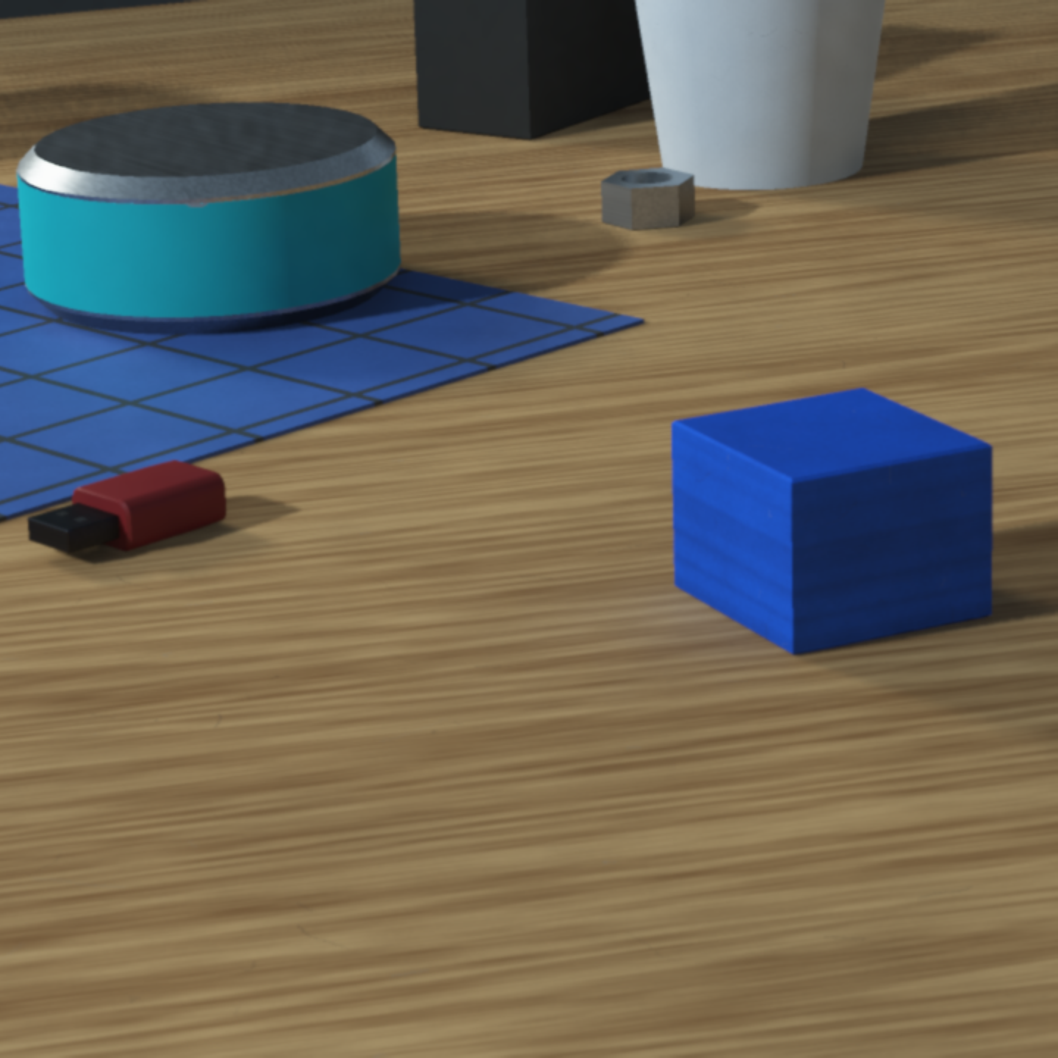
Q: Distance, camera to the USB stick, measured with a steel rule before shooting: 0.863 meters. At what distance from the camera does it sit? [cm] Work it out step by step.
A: Distance from the camera = 86.3 cm (your figure)
No estimate is needed, so the answer is 86.3 cm.
